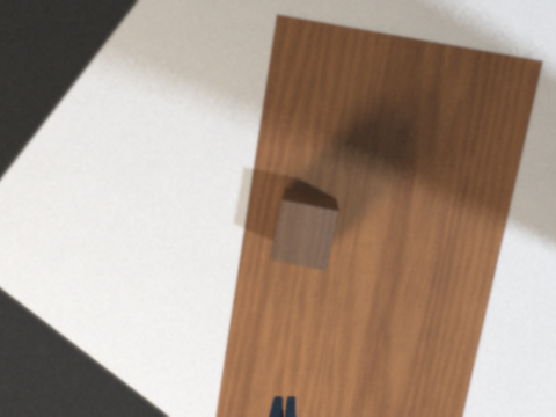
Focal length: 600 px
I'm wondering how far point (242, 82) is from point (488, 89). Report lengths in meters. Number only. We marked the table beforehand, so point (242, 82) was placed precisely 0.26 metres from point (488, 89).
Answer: 0.26
